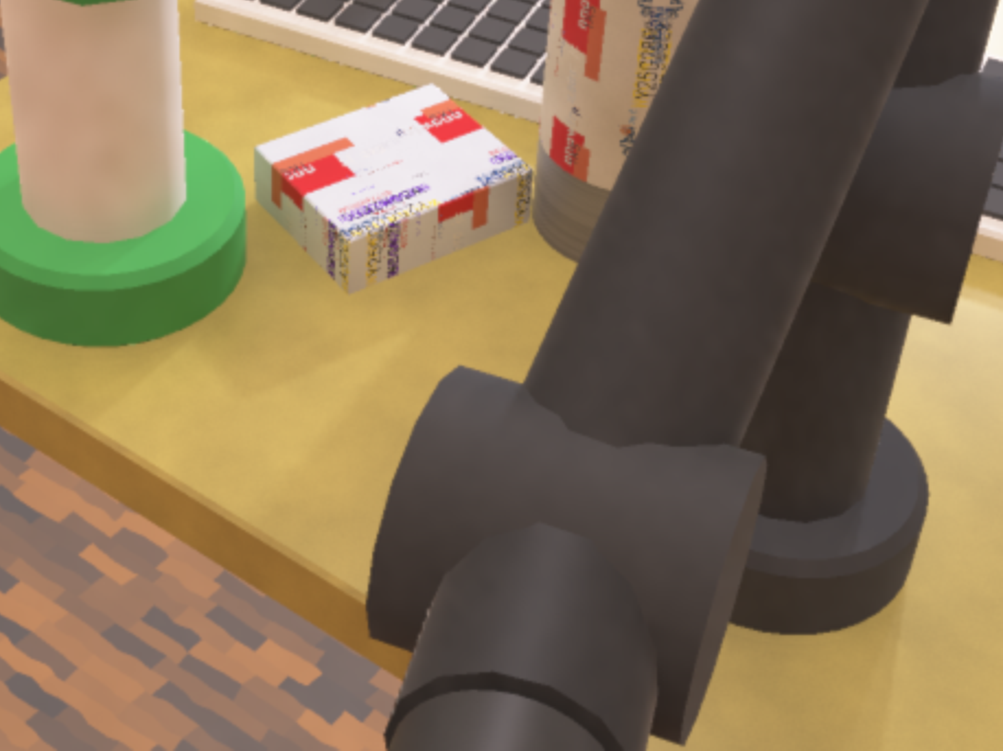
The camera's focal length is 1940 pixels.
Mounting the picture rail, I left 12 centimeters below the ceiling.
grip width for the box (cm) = 9
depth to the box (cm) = 75
